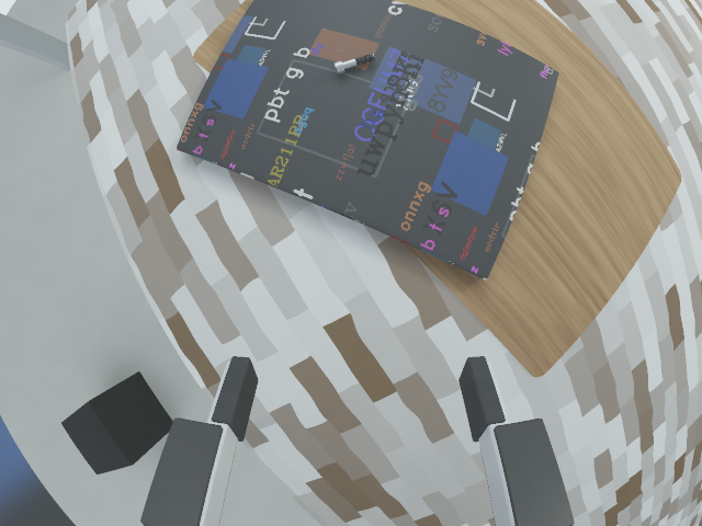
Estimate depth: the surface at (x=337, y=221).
The surface at (x=337, y=221) sits about 181 millimetres away.
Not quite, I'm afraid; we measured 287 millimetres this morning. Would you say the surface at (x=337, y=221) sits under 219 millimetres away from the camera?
no
